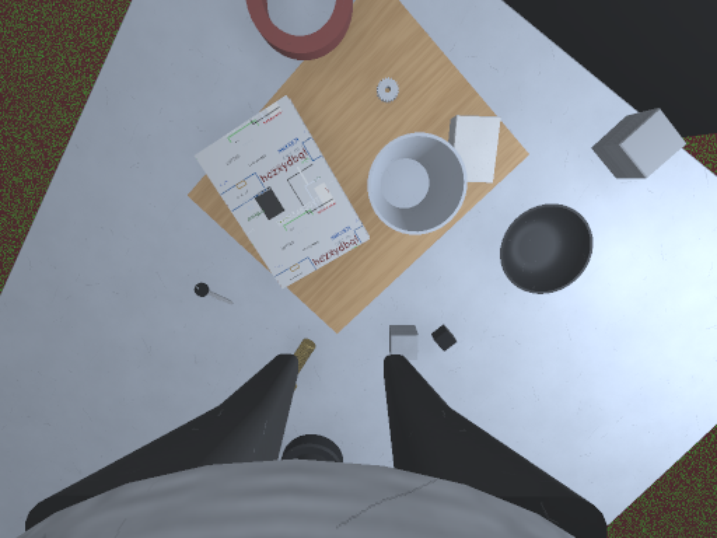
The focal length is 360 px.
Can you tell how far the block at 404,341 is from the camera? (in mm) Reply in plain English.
I'd estimate 443 mm.
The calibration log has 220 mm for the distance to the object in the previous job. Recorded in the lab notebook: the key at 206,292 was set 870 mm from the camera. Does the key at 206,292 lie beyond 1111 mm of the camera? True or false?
false
